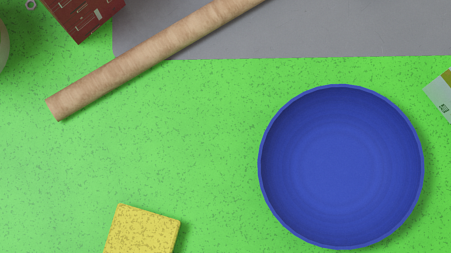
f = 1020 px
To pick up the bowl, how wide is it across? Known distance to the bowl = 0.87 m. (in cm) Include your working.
Depth = 87.0 cm (from the question)
Opposite edges: (257, 166), (424, 166)
Span in pixels = 424 − 257 = 167 px
Physical span = depth × span in pixels ÷ focal length = 87.0 × 167 ÷ 1020 = 14.2 cm
